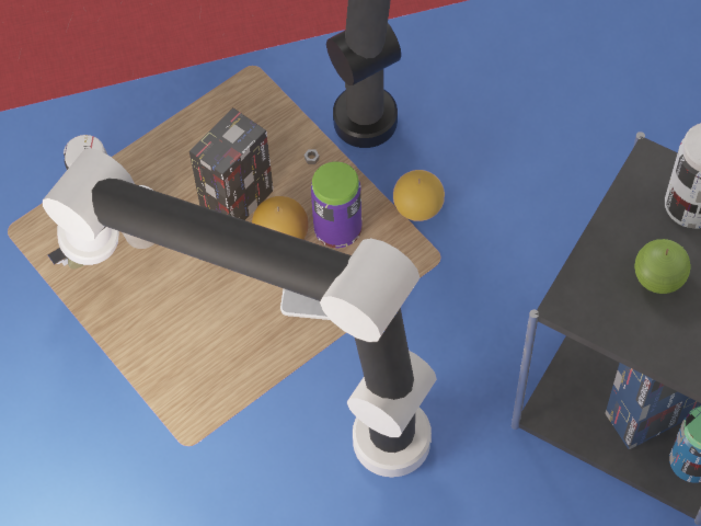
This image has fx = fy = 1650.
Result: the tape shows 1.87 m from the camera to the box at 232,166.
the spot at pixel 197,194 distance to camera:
1.96 m
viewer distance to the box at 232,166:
1.87 m
